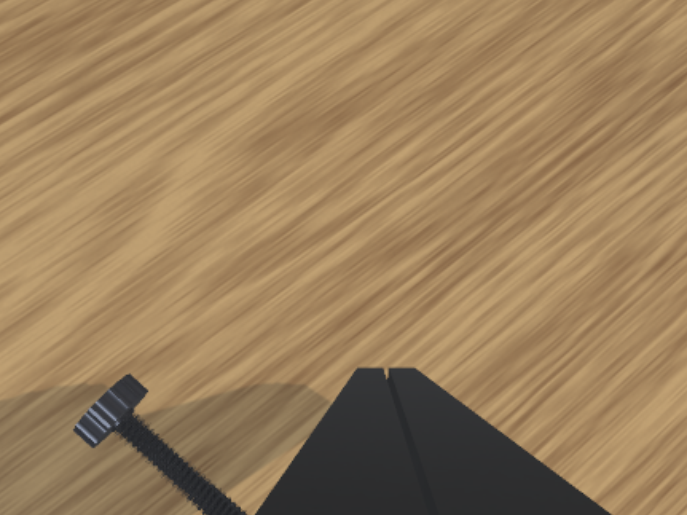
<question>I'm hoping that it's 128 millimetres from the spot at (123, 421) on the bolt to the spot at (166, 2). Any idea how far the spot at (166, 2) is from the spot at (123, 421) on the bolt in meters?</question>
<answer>I'd say 0.079 metres.</answer>
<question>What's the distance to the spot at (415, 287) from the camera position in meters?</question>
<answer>Roughly 0.117 metres from the viewpoint.</answer>
